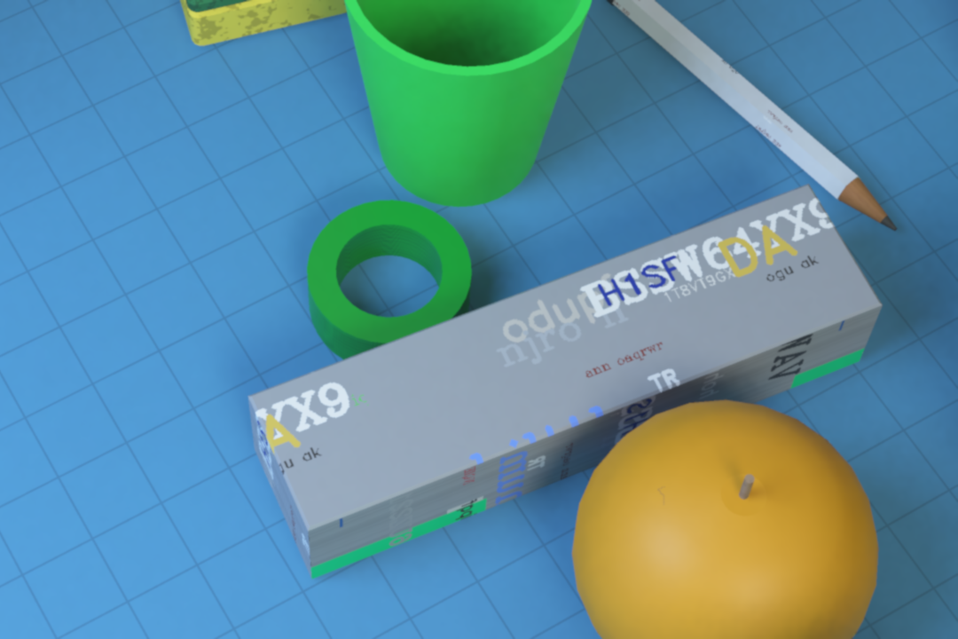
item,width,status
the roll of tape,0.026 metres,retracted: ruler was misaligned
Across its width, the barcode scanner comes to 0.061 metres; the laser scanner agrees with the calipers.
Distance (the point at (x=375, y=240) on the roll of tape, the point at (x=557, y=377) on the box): 0.084 metres
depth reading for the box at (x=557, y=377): 0.628 metres
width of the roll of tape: 0.05 metres
